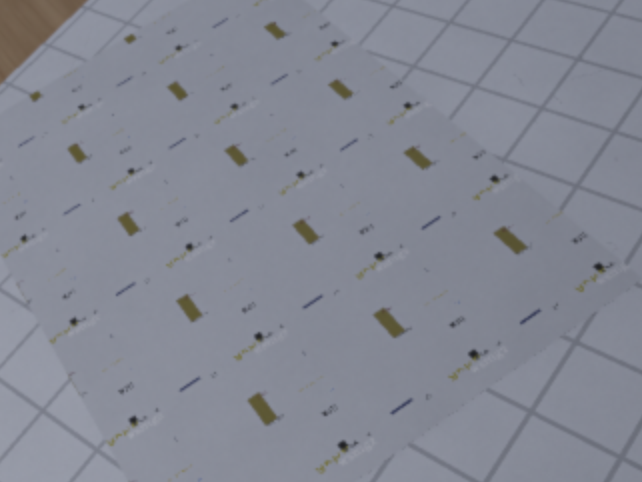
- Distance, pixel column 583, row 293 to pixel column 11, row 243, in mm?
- ~266 millimetres
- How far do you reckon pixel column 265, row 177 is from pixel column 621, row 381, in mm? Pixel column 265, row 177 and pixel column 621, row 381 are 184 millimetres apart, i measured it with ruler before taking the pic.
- 184 millimetres
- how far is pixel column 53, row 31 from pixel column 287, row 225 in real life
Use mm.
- ~222 millimetres
